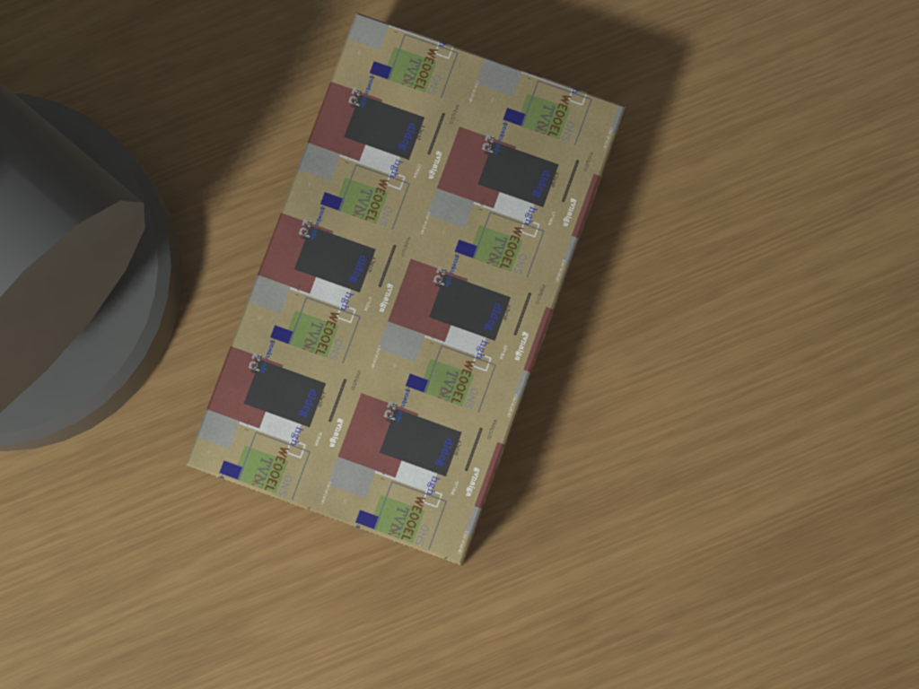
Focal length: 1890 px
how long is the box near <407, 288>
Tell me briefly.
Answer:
About 17.1 cm, I think.
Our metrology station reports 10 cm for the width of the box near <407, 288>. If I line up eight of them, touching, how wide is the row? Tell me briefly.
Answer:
That comes to 80 cm.
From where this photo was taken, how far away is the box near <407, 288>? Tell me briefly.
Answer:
The depth is 65.1 cm.
